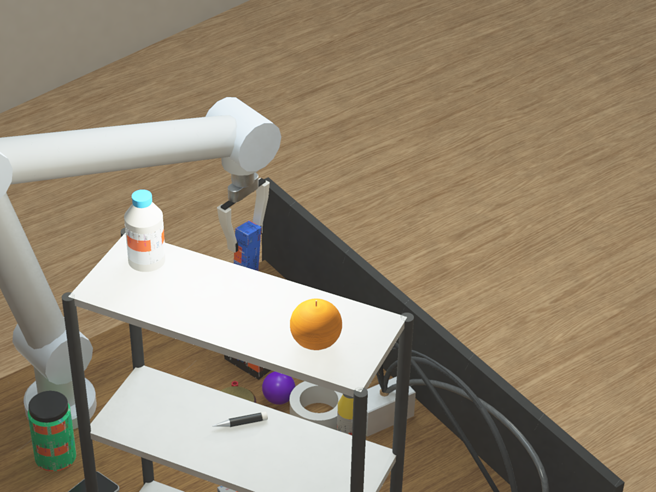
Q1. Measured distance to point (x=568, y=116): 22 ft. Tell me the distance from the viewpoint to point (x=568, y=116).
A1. The camera is 22 ft from point (x=568, y=116).

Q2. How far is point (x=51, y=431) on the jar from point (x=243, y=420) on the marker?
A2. 2 ft

